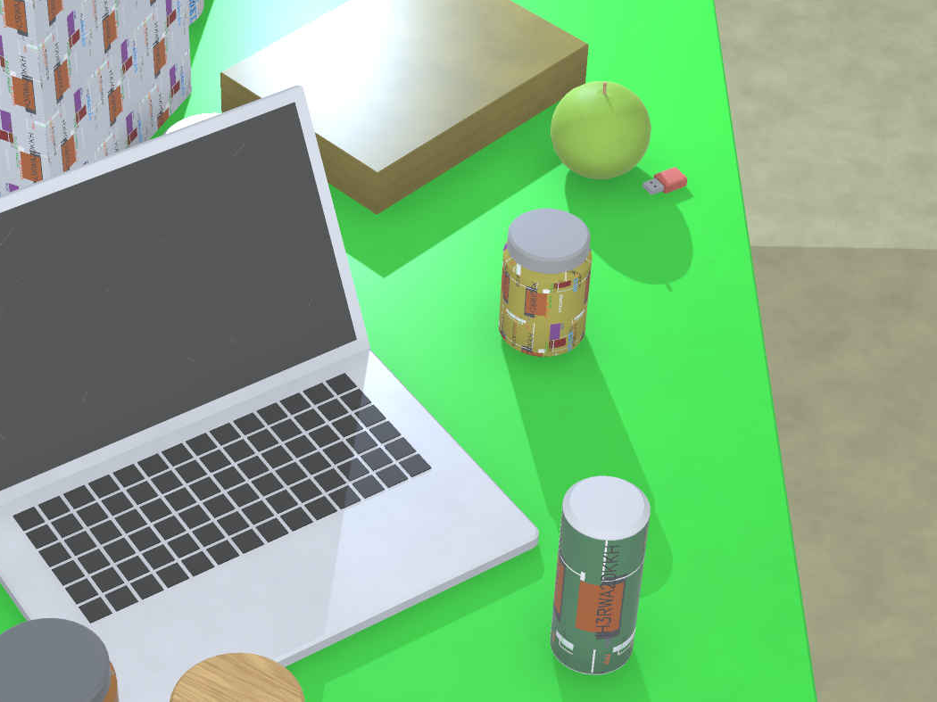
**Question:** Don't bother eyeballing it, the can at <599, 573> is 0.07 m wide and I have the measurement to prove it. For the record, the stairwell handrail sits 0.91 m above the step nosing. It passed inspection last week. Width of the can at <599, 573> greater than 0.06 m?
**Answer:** yep

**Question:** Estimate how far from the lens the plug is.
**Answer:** approx. 2.59 m

